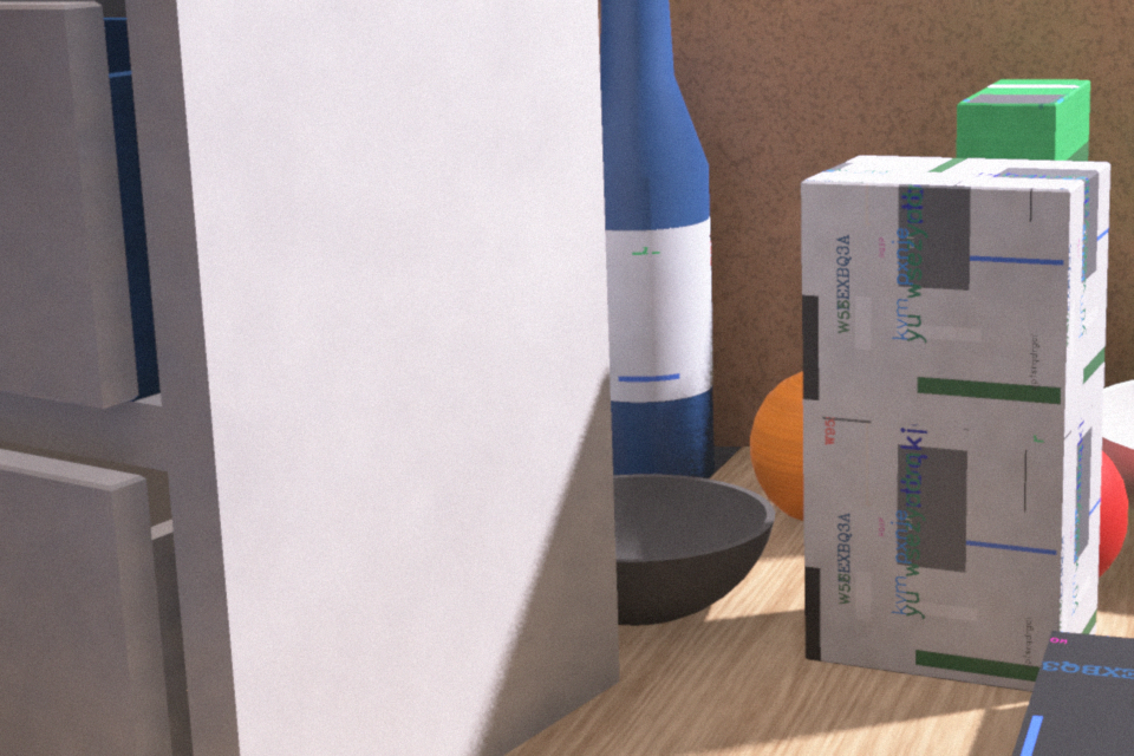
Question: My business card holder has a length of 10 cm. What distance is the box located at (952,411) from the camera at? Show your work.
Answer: Real span ≈ 17.1 cm
Edges: (942, 678), (956, 159)
Apparent span = √((956 − 942)² + (678 − 159)²) = 519 px
Focal length ≈ 1970 px
Distance from the camera = focal length × real span / apparent span = 1970 × 17.1 / 519 = 64.9 cm
